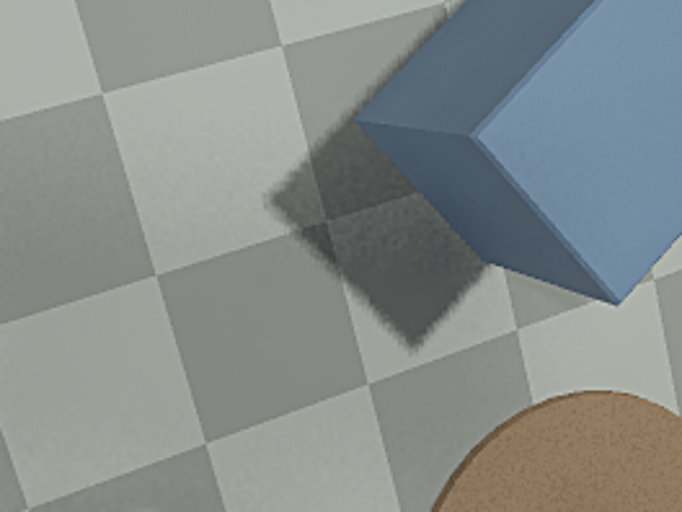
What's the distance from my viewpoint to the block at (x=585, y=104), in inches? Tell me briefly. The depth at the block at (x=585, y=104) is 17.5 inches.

The distance between the lens and the block at (x=585, y=104) is 17.5 inches.

